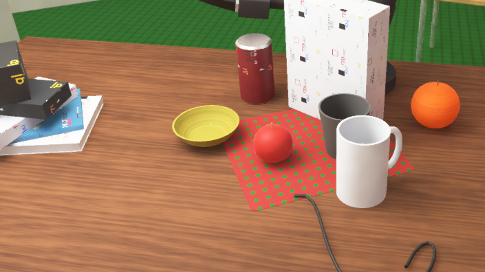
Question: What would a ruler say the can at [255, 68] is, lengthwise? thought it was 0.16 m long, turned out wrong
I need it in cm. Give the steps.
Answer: Depth: about 107.3 cm
Edges: (252, 34), (259, 104)
Apparent span = sqrt((259 - 252)^2 + (104 - 34)^2) = 70 px
Focal length: about 580 px
True span = depth * apparent span / focal length = 107.3 * 70 / 580 = 12.9 cm
